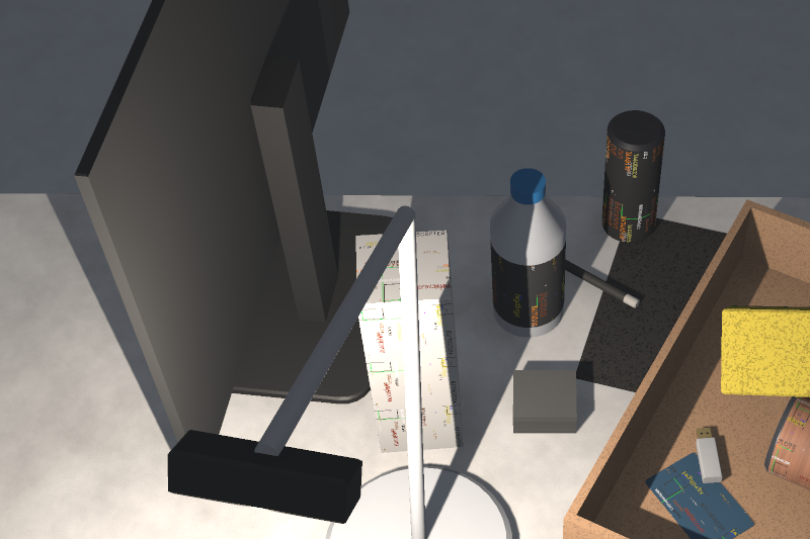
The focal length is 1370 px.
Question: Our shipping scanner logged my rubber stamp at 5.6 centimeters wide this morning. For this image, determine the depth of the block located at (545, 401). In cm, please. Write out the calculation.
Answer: Physical size ≈ 5.5 cm
Opposite edges: (513, 401), (576, 401)
Apparent size = 576 - 513 = 63 px
Distance = focal length * physical size / apparent size = 1370 * 5.5 / 63 = 119.6 cm
